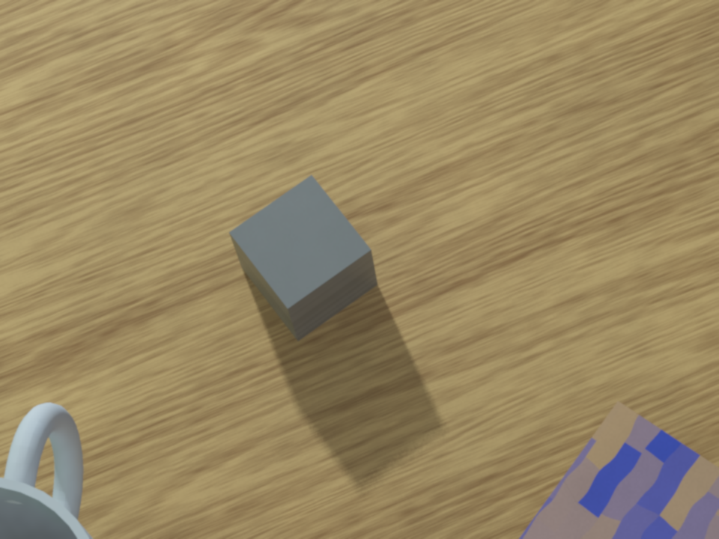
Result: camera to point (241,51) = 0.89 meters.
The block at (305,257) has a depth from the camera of 0.81 meters.
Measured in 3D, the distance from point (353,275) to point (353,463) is 0.07 meters.
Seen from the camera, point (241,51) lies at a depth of 0.89 meters.
